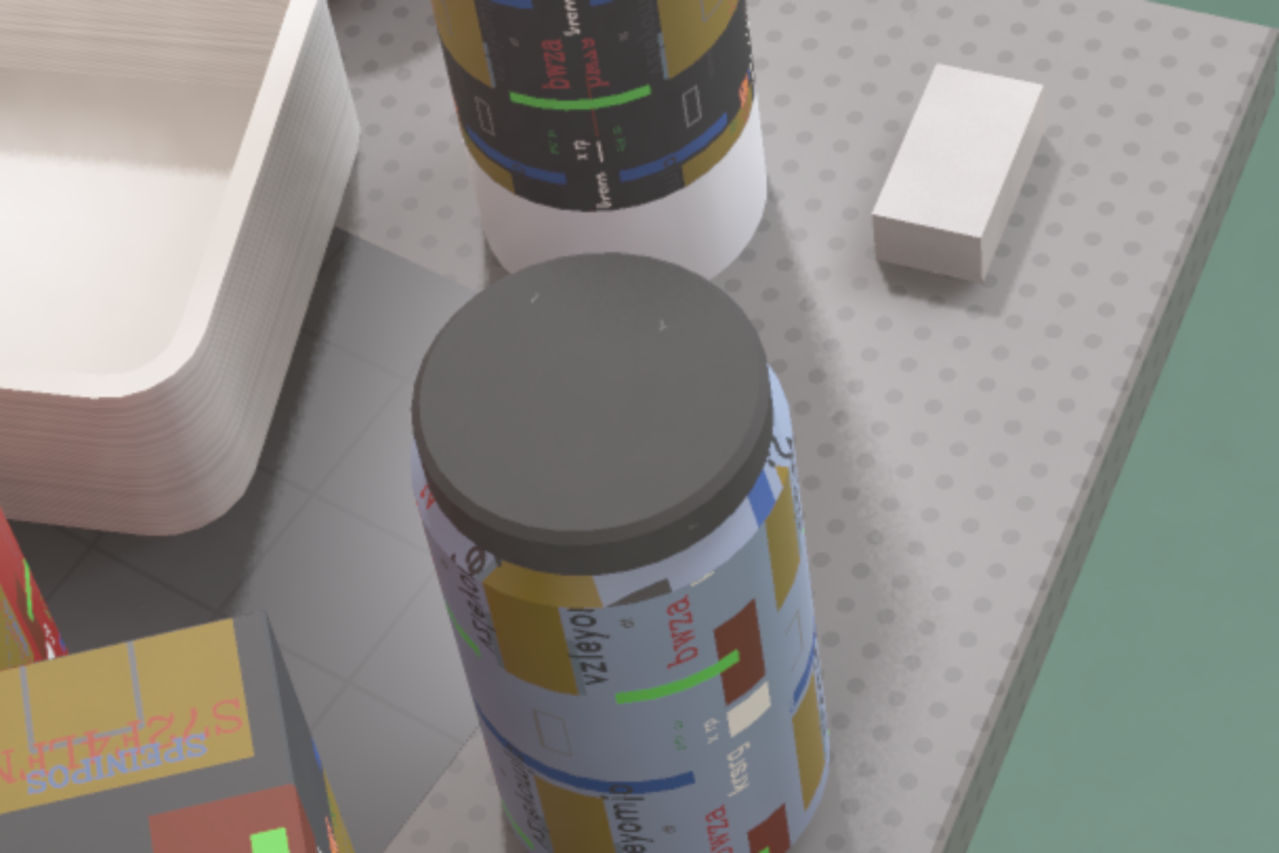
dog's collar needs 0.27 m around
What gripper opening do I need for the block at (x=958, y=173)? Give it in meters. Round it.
~0.03 m.

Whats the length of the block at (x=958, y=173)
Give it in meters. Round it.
~0.06 m.

